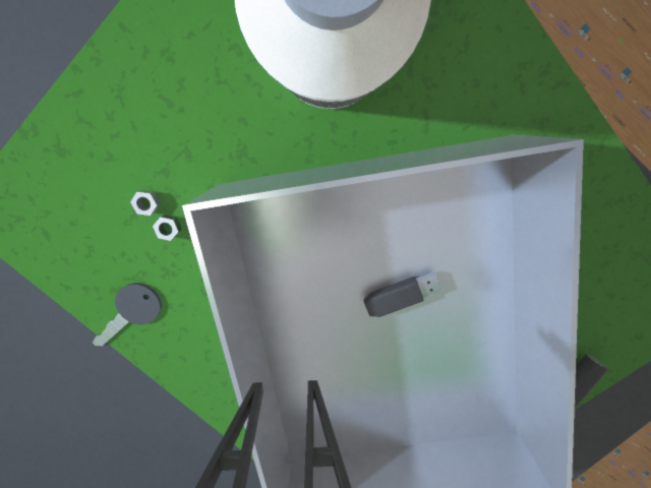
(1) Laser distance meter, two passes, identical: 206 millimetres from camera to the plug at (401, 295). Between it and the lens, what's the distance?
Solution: 206 millimetres
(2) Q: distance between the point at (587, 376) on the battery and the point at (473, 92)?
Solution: around 173 millimetres
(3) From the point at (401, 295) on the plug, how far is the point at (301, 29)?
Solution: around 146 millimetres
